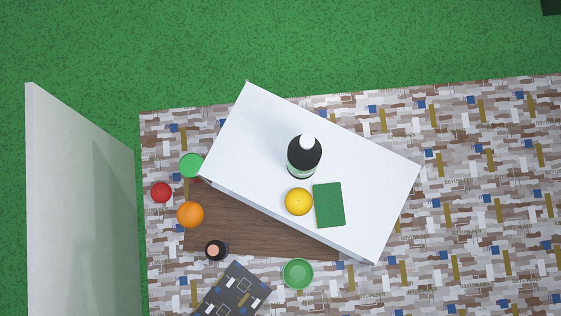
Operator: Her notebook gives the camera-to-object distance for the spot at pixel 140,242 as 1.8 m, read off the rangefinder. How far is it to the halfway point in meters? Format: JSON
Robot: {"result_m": 0.9}
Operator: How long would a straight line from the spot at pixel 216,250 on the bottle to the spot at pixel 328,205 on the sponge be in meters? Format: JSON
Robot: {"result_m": 0.28}
